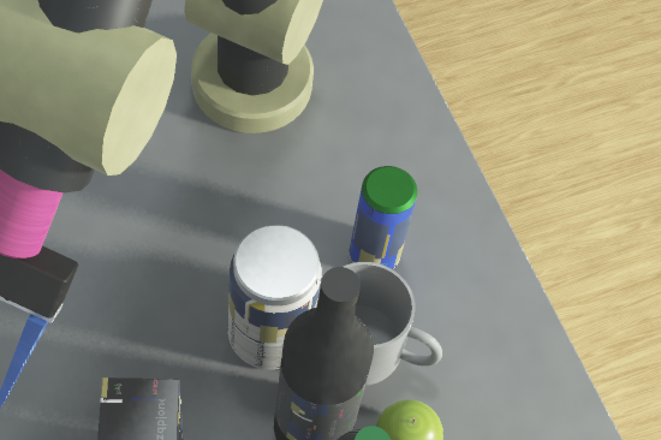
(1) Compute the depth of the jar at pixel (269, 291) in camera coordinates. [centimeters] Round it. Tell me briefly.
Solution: 114 centimetres, roughly.
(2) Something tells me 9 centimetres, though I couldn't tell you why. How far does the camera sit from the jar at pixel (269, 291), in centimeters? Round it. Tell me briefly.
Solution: Estimated at 114 centimetres.
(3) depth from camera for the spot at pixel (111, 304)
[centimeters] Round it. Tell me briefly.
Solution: About 129 centimetres from the camera.
